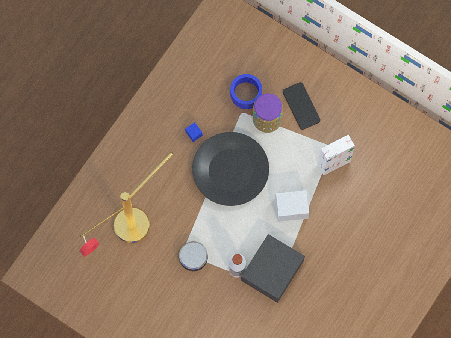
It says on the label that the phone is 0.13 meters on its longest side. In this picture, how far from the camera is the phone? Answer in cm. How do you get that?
Physical size ≈ 13.0 cm, as given
Endpoints: (291, 85), (311, 125)
Size in pixels = √((311 − 291)² + (125 − 85)²) = 45 px
Focal length ≈ 1640 px
Distance from the camera = focal length × physical size ÷ size in pixels = 1640 × 13.0 ÷ 45 = 473.8 cm
